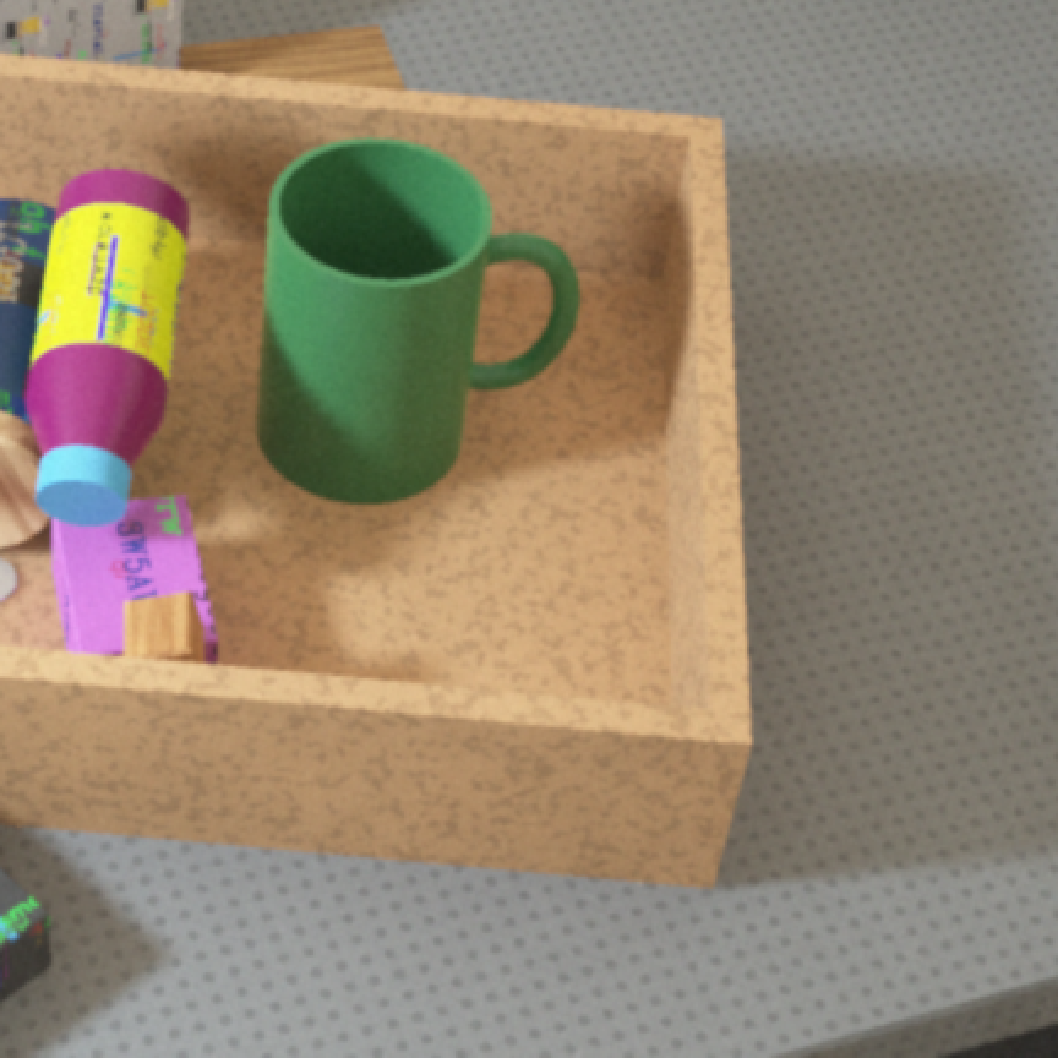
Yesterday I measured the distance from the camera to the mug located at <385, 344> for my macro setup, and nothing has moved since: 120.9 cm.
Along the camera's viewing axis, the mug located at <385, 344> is 120.9 cm out.
